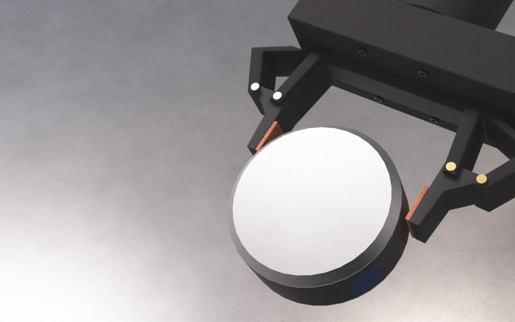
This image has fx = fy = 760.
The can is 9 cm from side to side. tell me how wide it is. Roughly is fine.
9 cm.

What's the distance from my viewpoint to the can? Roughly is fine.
38 cm.

